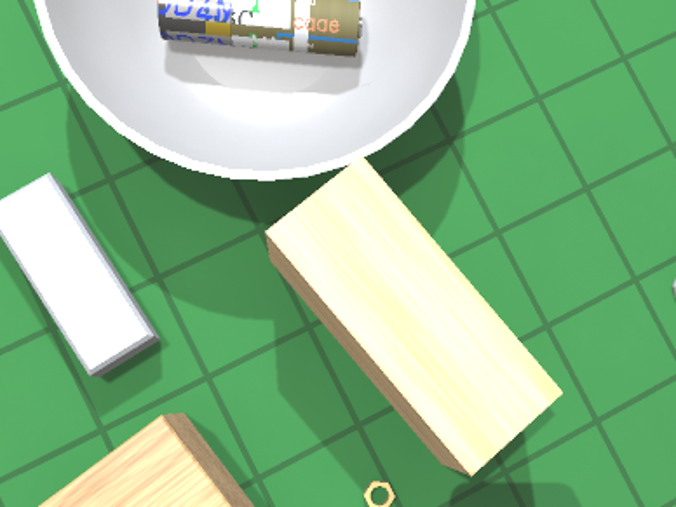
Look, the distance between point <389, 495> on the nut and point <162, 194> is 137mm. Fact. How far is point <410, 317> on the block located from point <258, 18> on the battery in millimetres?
~122mm
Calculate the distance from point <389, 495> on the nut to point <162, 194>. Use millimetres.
137mm
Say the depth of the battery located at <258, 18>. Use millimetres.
~299mm
